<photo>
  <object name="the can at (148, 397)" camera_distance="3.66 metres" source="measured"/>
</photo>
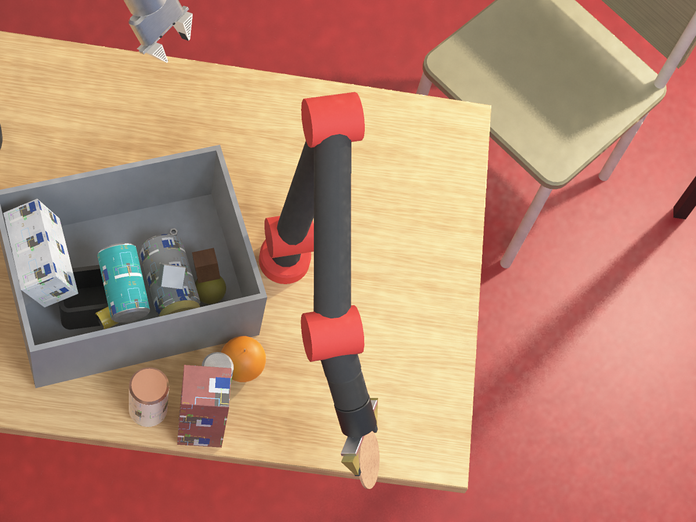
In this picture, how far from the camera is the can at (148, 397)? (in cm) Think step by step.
Depth ~ 366.0 cm (from the question)
No estimate is needed, so the answer is 366.0 cm.
